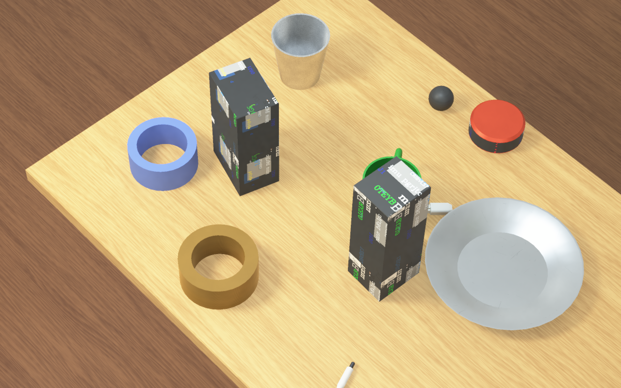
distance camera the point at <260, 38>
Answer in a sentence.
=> I'd say 235 cm.
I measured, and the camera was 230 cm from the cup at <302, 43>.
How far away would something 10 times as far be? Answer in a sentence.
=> Going by the figure you gave, it's 2300 cm.
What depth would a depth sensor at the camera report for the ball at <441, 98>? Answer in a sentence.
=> The depth is 224 cm.
